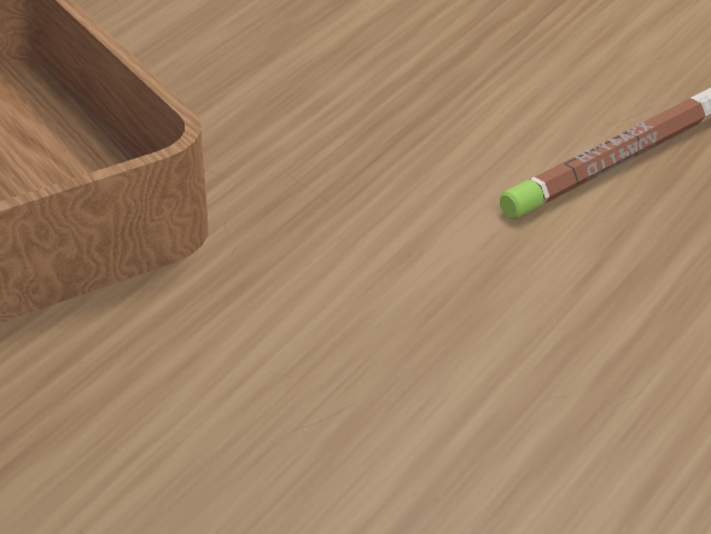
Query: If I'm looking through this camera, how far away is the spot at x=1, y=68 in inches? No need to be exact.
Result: 29 inches
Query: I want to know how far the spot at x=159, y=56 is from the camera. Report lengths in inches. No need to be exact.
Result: 30 inches
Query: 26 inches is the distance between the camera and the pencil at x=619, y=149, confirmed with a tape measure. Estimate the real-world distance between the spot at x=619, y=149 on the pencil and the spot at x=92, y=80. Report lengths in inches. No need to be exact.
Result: 8 inches
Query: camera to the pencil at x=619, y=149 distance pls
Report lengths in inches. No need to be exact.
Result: 26 inches
